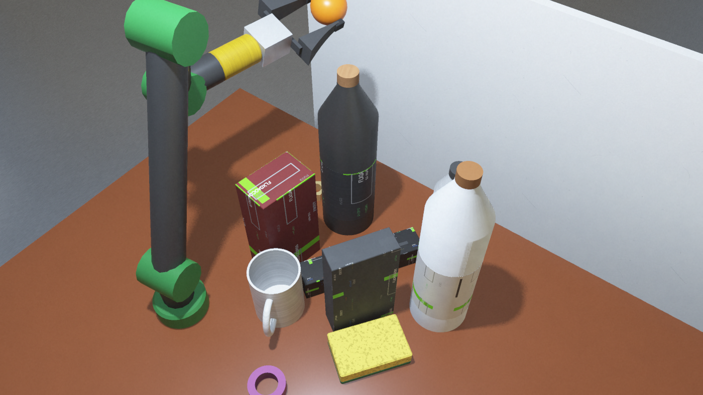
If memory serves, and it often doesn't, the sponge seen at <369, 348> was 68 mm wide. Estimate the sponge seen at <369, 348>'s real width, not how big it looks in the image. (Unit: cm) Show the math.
Depth ~ 83.2 cm
Endpoints: (362, 323), (377, 373)
Apparent size = sqrt((377 - 362)**2 + (373 - 323)**2) = 52 px
Focal length ~ 580 px
Physical size = depth * apparent size / focal length = 83.2 * 52 / 580 = 7.5 cm
